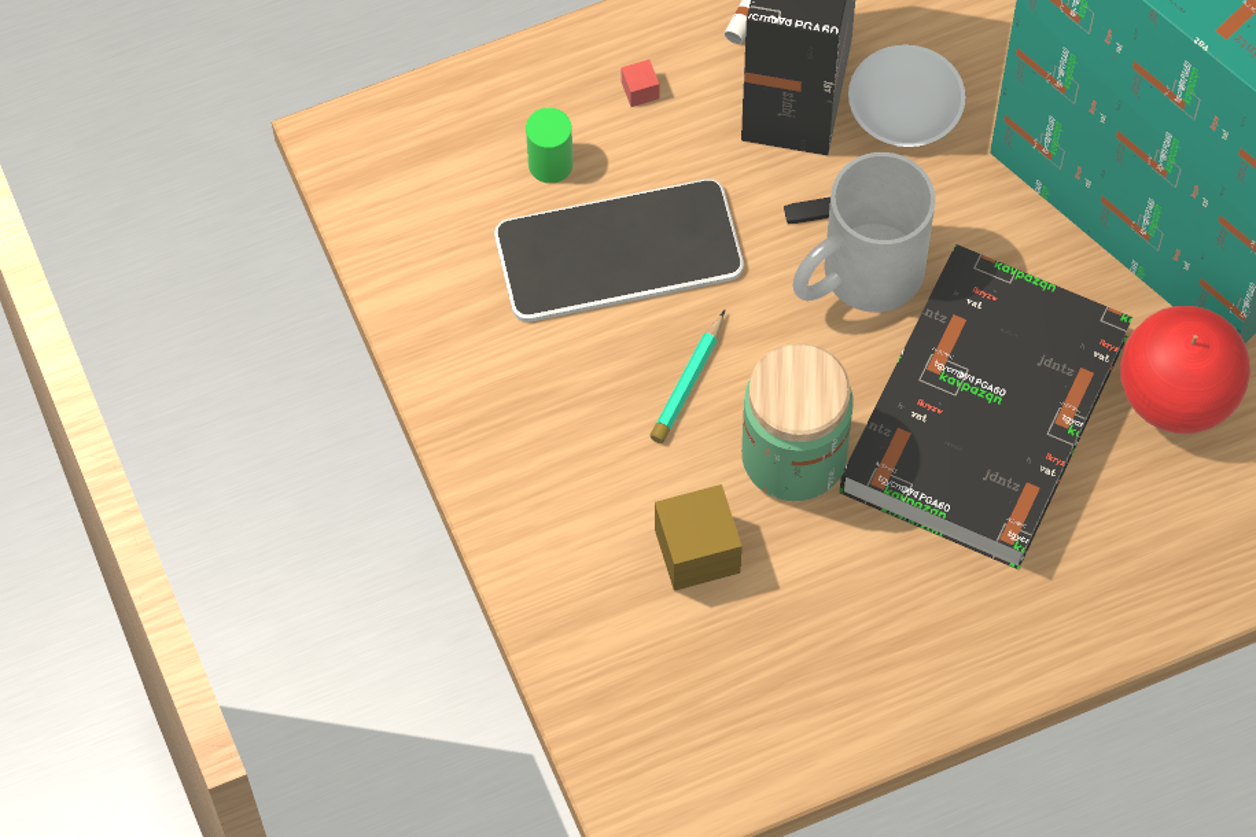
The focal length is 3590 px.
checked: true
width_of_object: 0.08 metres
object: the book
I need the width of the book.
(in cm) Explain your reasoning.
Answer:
Actual size = 8.0 cm, as given
No estimate is needed, so the answer is 8.0 cm.
